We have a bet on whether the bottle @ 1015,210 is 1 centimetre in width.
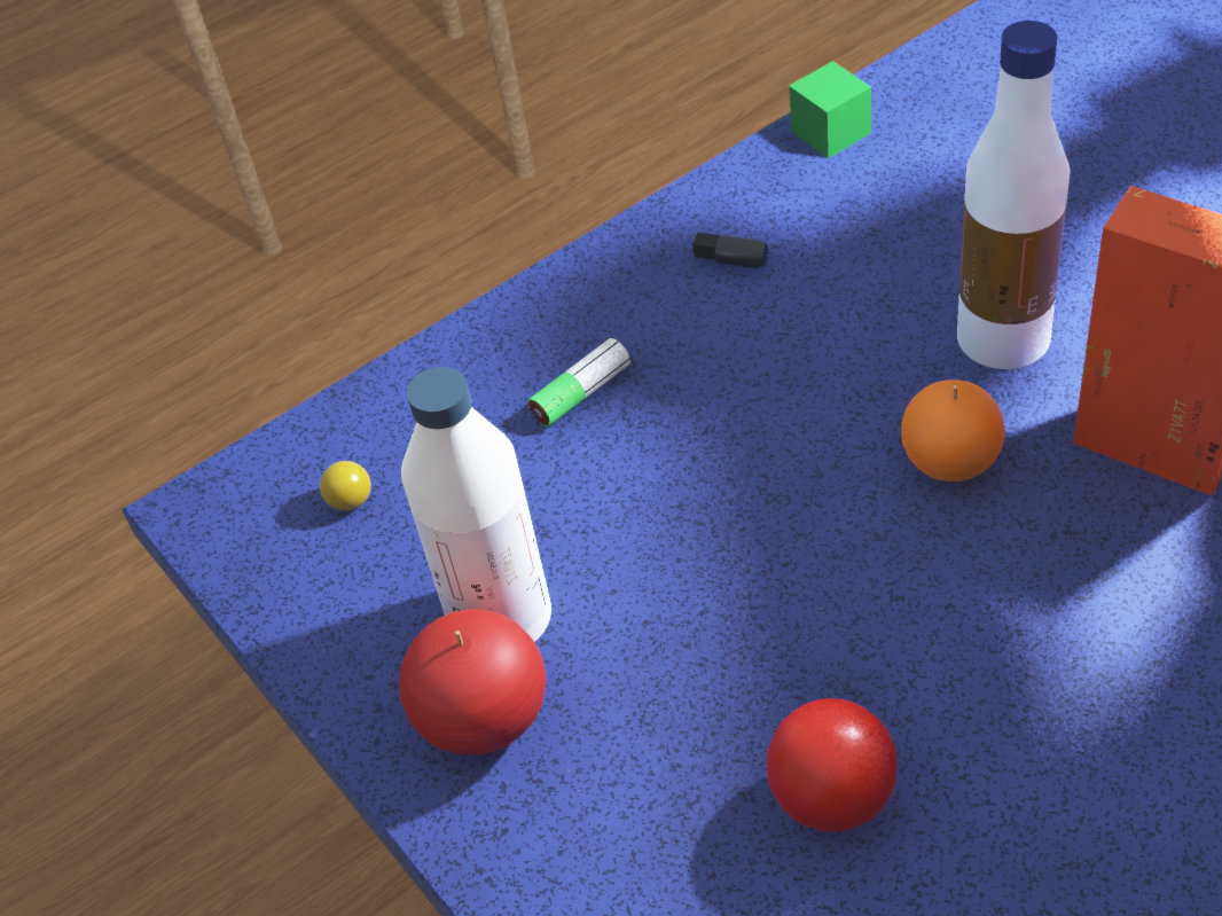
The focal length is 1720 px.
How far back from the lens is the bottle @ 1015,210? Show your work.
Actual span ≈ 5.8 cm
Edges: (966, 190), (1066, 198)
Apparent span = √((1066 − 966)² + (198 − 190)²) = 100 px
Depth = focal length × actual span ÷ apparent span = 1720 × 5.8 ÷ 100 = 99.8 cm
